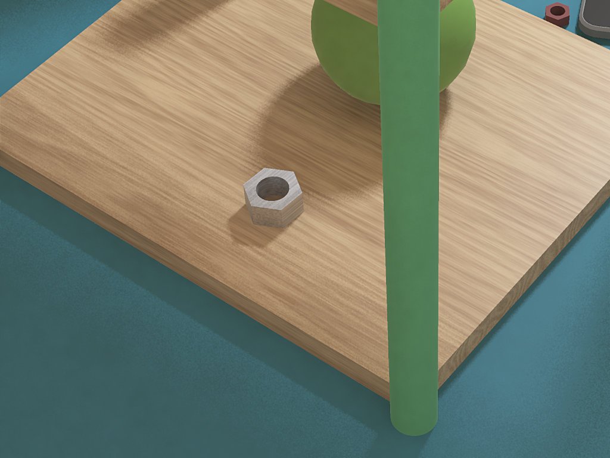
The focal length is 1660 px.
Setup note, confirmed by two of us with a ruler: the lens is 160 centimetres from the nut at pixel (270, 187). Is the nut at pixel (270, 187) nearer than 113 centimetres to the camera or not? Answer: no
